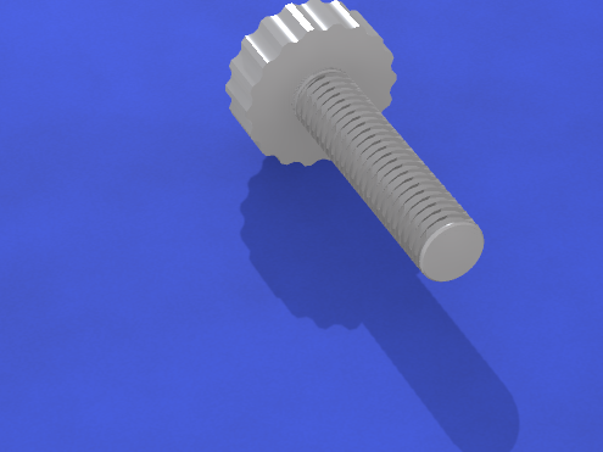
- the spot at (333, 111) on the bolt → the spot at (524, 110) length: 6.2 cm
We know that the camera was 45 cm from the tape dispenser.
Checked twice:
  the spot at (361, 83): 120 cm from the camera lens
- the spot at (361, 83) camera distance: 120 cm
